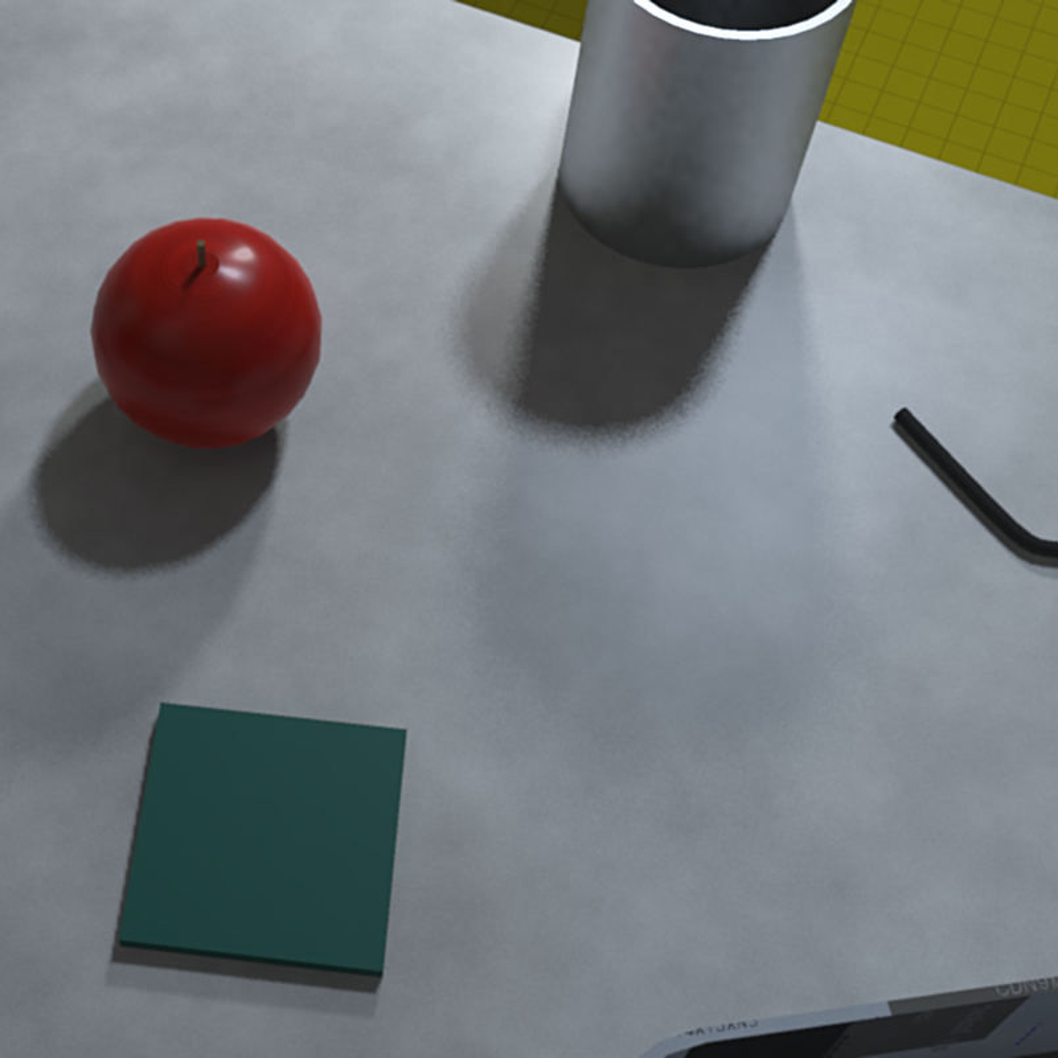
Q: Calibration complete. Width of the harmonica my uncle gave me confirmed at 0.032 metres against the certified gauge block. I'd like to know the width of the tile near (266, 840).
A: 0.074 metres
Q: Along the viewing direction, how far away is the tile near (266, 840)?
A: 0.539 metres
